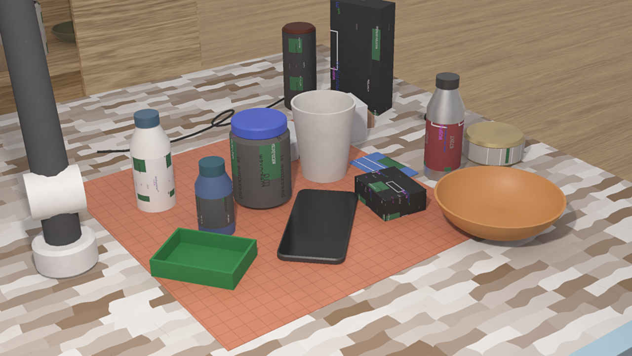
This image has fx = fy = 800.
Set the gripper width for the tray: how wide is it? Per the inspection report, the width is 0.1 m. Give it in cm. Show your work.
Actual size = 10.0 cm (your figure)
There's nothing to calculate: the width is 10.0 cm.
